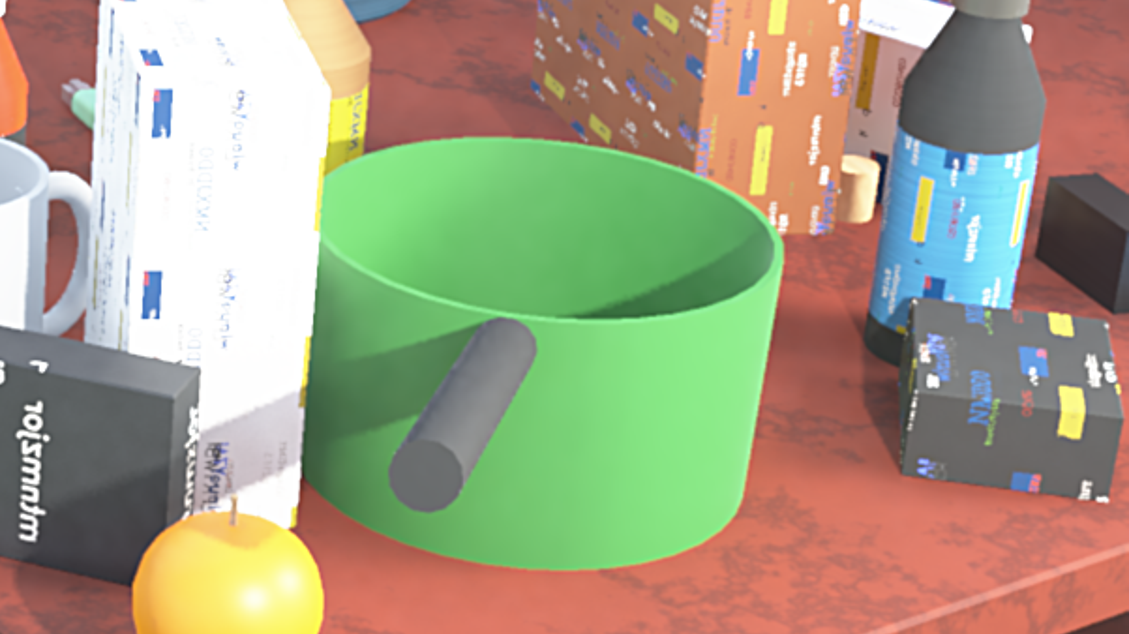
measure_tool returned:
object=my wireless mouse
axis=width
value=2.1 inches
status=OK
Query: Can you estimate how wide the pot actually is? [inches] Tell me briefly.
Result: Somewhere near 6.3 inches.
